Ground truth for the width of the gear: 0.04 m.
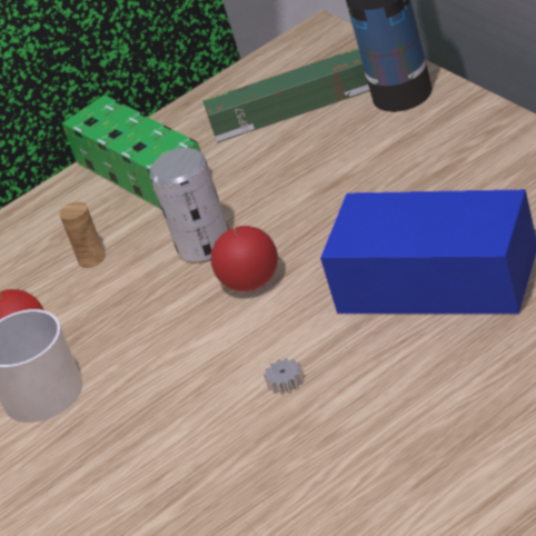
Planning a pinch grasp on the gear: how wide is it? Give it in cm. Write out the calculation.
Actual size: about 4.0 cm (from the question)
Answer: 4.0 cm
